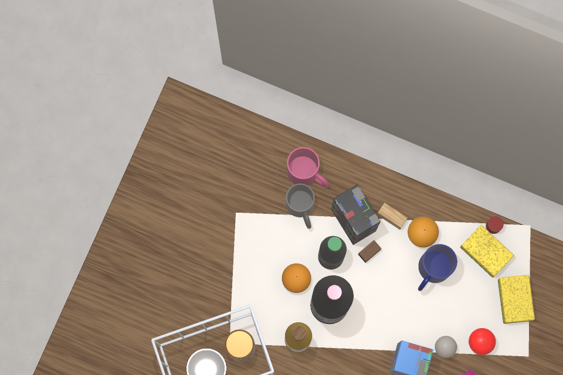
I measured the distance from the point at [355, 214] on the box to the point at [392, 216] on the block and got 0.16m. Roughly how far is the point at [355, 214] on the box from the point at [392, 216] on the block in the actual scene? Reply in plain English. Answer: Straight-line distance, the point at [355, 214] on the box to the point at [392, 216] on the block: 0.16m.
